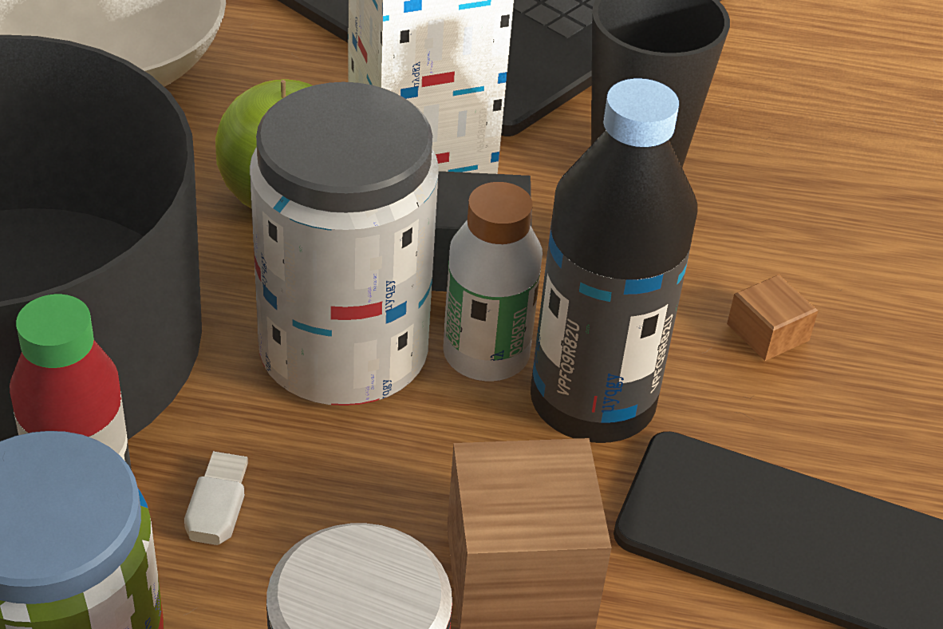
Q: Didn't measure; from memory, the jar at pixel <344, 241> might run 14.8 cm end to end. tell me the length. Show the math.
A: Distance ≈ 76.6 cm
Edges: (344, 82), (344, 405)
Apparent size = 405 − 82 = 323 px
Focal length ≈ 1610 px
Actual size = distance × apparent size / focal length = 76.6 × 323 / 1610 = 15.4 cm
